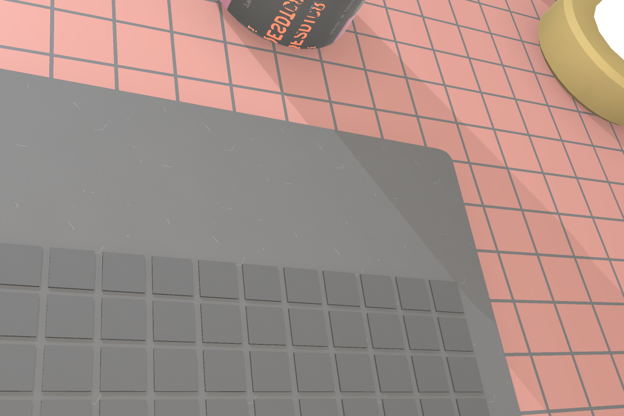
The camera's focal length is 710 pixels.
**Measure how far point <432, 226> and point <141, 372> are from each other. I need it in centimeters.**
16.7

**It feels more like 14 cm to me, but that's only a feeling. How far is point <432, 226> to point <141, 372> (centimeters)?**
16.7

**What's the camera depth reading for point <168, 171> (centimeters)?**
30.4

